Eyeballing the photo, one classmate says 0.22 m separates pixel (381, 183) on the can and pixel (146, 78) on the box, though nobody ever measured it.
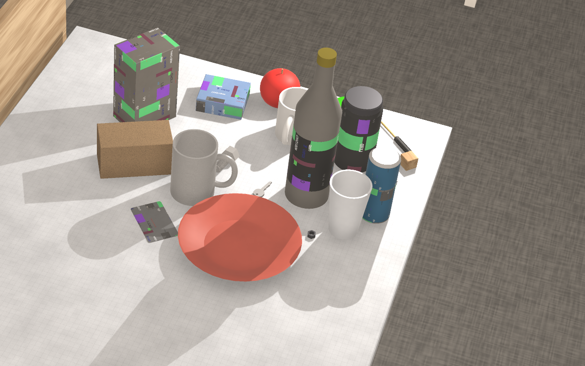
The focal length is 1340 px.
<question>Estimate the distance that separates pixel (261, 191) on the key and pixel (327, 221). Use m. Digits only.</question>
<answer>0.13</answer>
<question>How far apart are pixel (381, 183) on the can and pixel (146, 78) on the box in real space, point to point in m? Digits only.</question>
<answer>0.45</answer>
